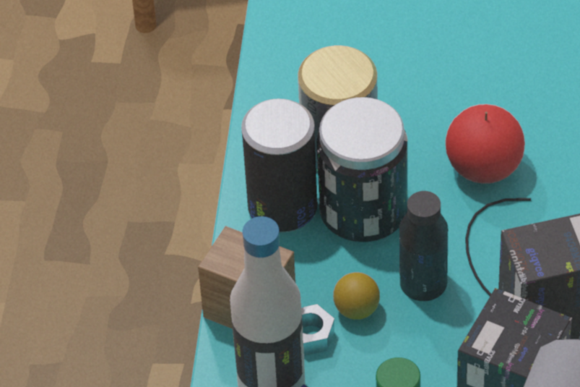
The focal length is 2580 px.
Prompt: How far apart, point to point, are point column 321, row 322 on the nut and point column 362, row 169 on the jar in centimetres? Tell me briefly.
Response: approx 14cm

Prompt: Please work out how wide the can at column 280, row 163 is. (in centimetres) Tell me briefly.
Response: Just about 6cm.

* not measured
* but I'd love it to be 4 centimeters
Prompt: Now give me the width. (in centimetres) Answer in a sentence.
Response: It measures about 6cm.

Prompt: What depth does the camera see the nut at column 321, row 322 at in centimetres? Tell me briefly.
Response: Somewhere near 234cm.

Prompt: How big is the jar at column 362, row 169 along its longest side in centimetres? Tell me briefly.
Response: Approximately 14cm.

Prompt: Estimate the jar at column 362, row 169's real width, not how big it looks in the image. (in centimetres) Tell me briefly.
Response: 8cm, roughly.

